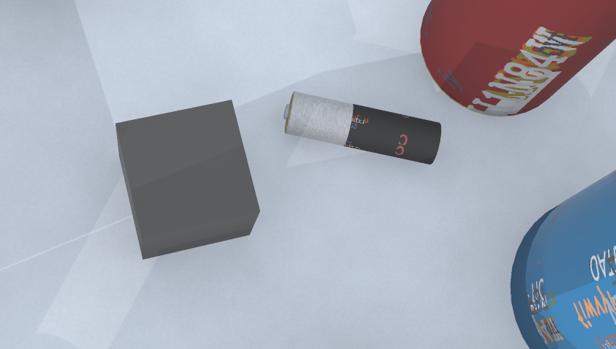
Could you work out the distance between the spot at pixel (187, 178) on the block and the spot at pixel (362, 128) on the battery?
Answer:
From the spot at pixel (187, 178) on the block to the spot at pixel (362, 128) on the battery it is 65 millimeters.
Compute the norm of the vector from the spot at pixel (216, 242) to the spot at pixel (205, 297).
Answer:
A string stretched from the spot at pixel (216, 242) to the spot at pixel (205, 297) would measure 18 millimeters.
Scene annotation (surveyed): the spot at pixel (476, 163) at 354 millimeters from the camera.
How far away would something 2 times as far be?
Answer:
That would be 708 millimeters.
